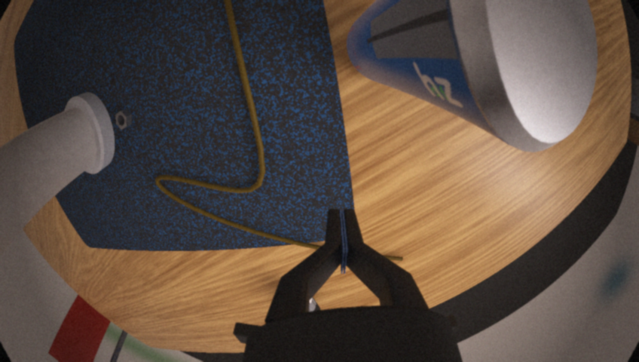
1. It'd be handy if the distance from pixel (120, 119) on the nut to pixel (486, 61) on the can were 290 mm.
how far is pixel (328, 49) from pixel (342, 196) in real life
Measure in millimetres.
120 mm
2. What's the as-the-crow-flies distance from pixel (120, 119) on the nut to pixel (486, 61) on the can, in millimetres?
248 mm
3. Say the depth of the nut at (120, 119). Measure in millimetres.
145 mm
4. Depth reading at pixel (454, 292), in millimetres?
301 mm
